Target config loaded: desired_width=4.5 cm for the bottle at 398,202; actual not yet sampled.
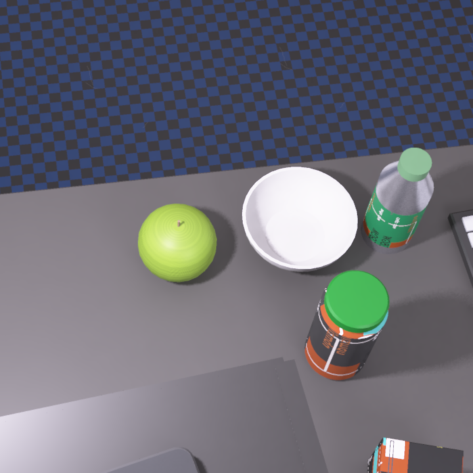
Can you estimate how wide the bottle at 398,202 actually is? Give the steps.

Distance ≈ 114.4 cm
Opposite edges: (374, 189), (424, 211)
Apparent size = √((424 − 374)² + (211 − 189)²) = 55 px
Focal length ≈ 1170 px
Physical size = distance × apparent size / focal length = 114.4 × 55 / 1170 = 5.4 cm
